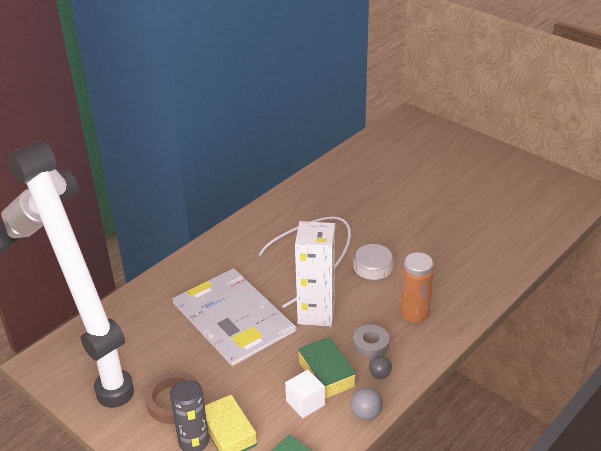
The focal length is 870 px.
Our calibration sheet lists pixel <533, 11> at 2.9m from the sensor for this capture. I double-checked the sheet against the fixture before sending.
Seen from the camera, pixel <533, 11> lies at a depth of 2.9m.
